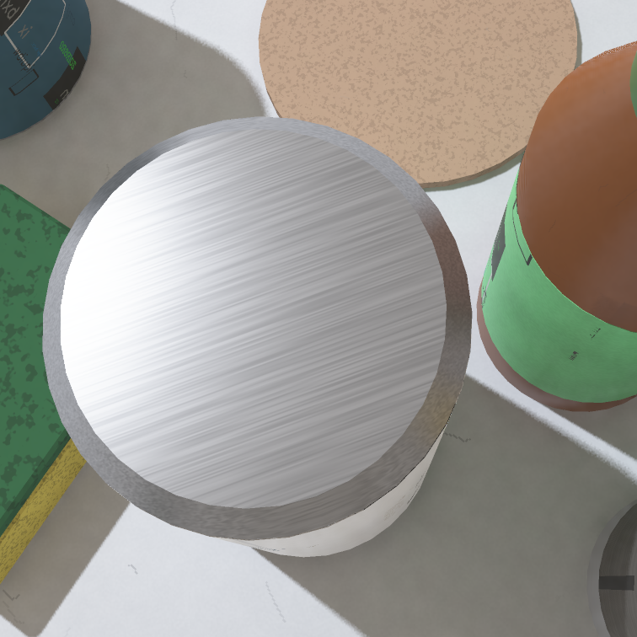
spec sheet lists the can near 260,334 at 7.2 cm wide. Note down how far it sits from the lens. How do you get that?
Real size = 7.2 cm (your figure)
Opposite edges: (60, 249), (453, 407)
Size in the image = sqrt((453 - 60)^2 + (407 - 249)^2) = 424 px
Focal length: about 1040 px
Depth = focal length * real size / size in the image = 1040 * 7.2 / 424 = 17.7 cm
